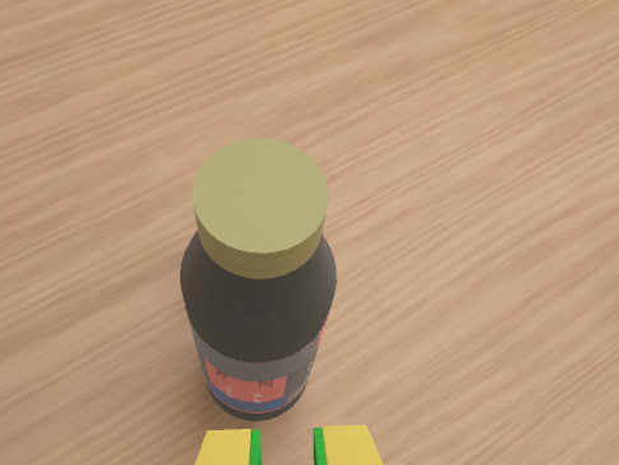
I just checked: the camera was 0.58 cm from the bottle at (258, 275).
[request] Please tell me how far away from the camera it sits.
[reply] It looks closer to 13.4 cm, so I'd double-check that 0.58 cm.
